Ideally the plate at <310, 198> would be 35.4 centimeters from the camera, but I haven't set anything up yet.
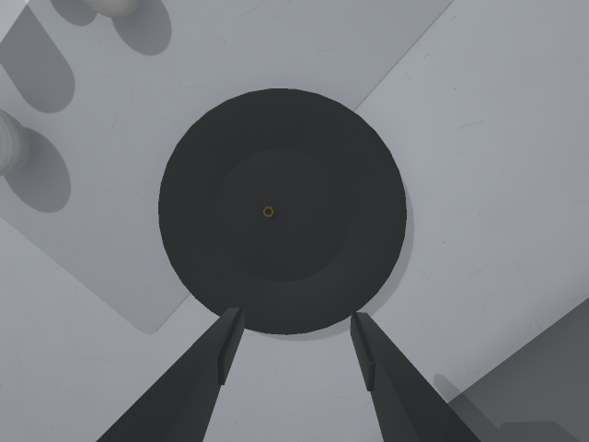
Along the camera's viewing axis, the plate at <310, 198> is 28.2 centimeters out.
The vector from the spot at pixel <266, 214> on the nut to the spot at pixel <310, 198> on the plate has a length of 4.6 centimeters.
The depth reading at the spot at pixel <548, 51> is 25.4 centimeters.
